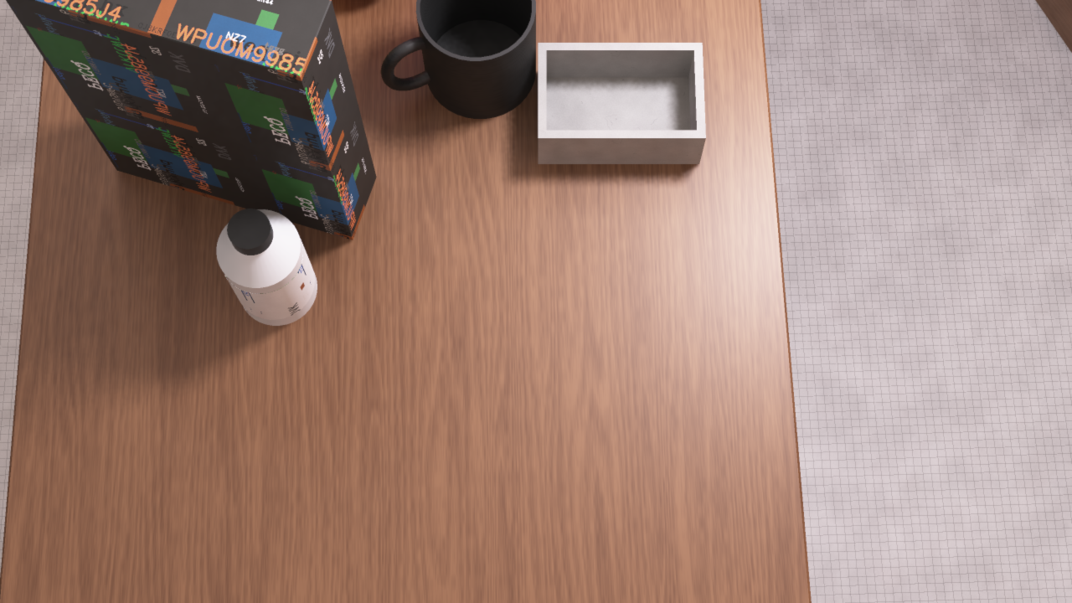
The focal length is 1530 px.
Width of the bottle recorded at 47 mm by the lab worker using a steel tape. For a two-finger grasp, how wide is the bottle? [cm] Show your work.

Real span ≈ 4.7 cm (given)
No estimate is needed, so the answer is 4.7 cm.
